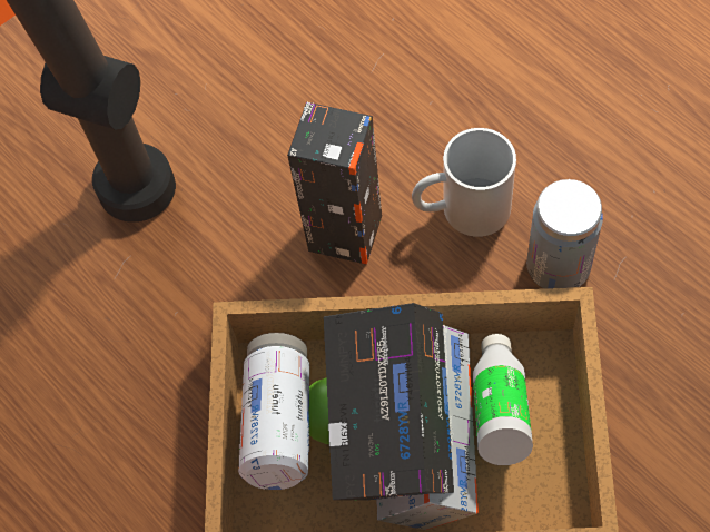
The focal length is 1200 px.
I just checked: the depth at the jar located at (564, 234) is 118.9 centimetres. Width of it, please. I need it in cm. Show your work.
Distance from the camera = 118.9 cm (as stated)
Endpoints: (531, 230), (598, 239)
Span in pixels = √((598 - 531)² + (239 - 230)²) = 68 px
Physical span = distance from the camera · span in pixels / focal length = 118.9 · 68 / 1200 = 6.7 cm
